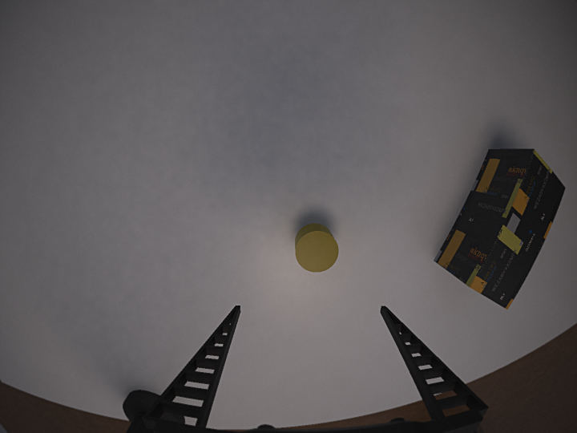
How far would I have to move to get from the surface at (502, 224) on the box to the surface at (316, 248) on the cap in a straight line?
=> 154 mm
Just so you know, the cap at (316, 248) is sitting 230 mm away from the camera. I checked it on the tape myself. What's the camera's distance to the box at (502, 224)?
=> 185 mm
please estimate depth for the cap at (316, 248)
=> 230 mm
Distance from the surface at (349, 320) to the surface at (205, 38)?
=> 321 mm
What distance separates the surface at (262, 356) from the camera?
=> 286 mm
